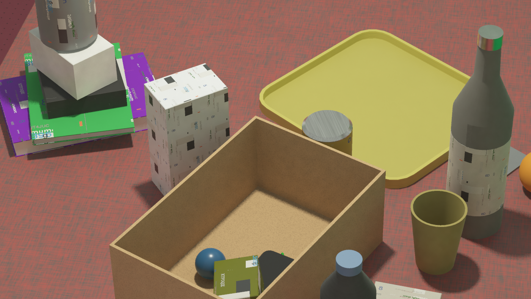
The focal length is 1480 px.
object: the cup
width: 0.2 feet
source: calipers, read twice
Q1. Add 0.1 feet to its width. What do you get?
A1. 0.3 feet.

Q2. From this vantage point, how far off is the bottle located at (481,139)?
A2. 5.9 feet.

